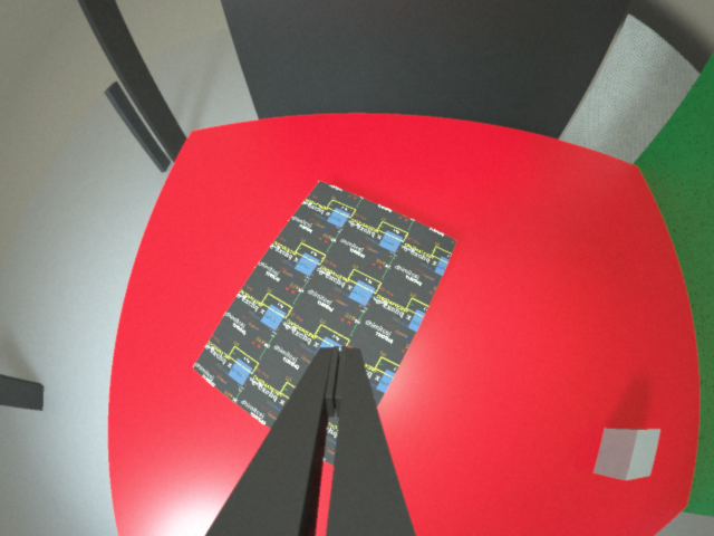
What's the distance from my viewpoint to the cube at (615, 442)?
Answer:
That's 14.1 centimeters.
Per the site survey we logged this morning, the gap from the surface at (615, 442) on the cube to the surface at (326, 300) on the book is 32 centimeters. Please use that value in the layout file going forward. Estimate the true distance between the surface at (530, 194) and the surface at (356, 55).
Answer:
I get 45.8 centimeters.
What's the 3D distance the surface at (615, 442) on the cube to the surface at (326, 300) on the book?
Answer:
It's 32 centimeters, as stated.
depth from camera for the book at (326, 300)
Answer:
That's 22.4 centimeters.
